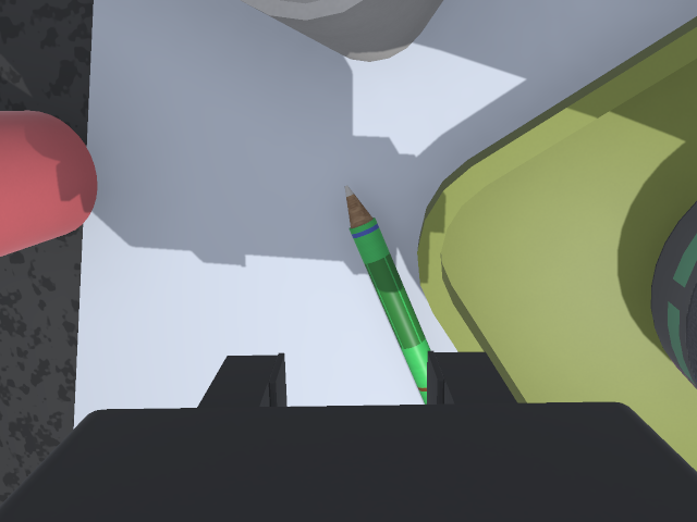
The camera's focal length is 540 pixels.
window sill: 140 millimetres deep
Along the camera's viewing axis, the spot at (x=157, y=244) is 204 millimetres out.
